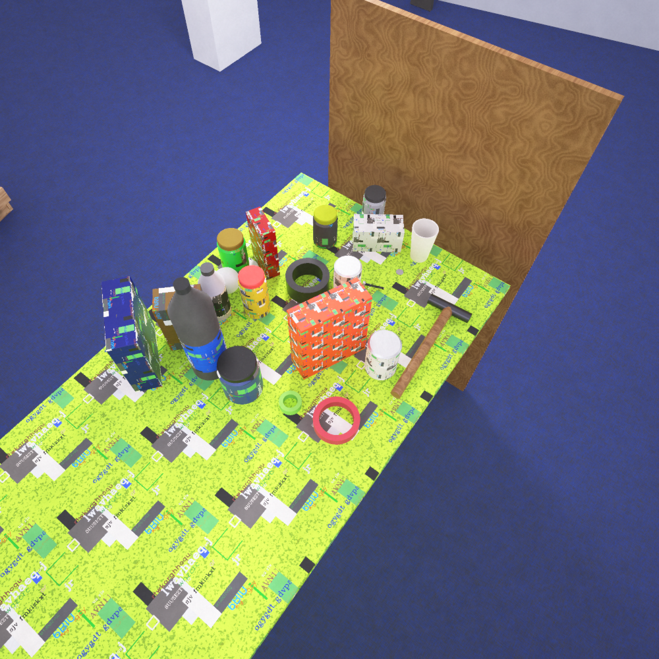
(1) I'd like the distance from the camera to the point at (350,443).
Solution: Estimated at 1.125 m.
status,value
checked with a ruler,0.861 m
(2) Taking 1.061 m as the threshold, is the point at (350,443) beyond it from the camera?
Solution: no
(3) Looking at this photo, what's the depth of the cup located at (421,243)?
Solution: 1.006 m.
